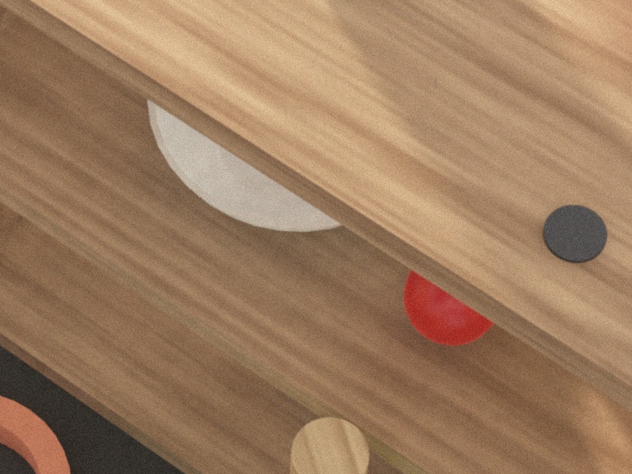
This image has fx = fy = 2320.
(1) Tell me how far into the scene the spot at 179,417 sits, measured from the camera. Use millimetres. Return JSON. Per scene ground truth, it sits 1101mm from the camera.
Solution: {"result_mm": 1101}
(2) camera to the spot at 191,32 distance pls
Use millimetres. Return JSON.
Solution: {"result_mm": 804}
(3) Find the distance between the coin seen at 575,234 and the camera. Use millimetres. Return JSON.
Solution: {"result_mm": 771}
